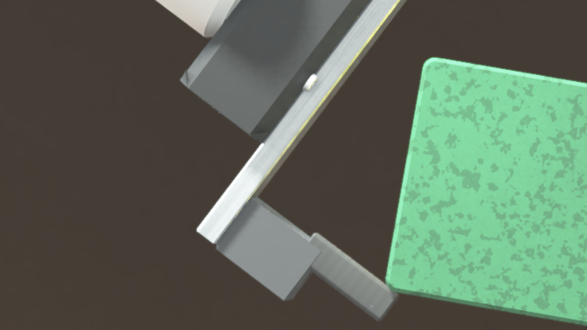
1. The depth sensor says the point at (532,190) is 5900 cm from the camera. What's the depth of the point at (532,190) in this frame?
About 58.7 cm, going by the photo. Is 5900 cm a typo?
